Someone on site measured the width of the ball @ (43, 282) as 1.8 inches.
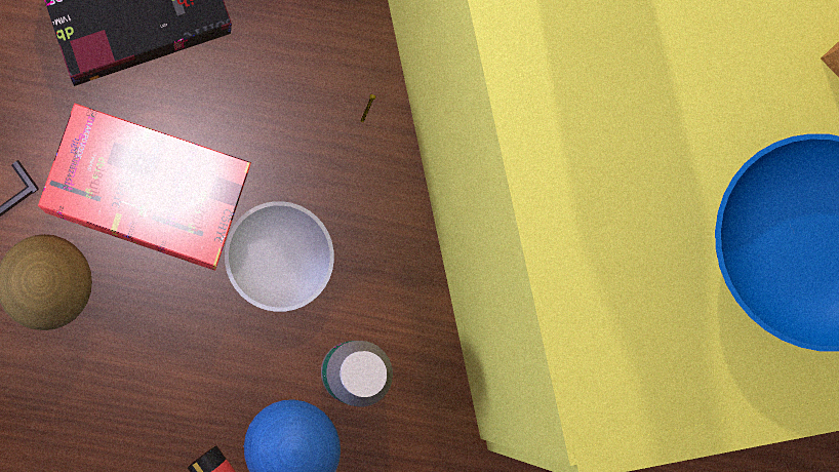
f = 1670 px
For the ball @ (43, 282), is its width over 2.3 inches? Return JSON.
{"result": false}
